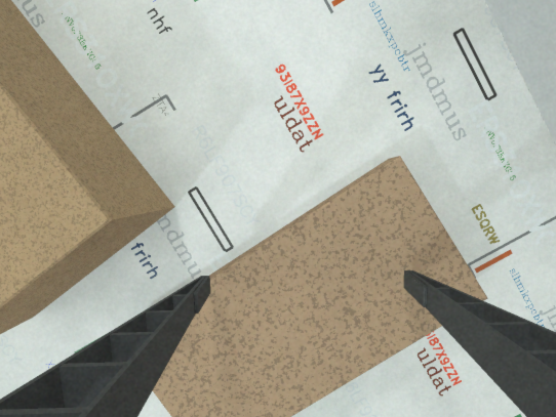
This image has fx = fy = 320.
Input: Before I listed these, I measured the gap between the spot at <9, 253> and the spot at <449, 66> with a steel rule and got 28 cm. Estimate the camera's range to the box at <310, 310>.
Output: 20.8 cm
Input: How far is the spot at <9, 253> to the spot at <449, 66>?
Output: 28 cm
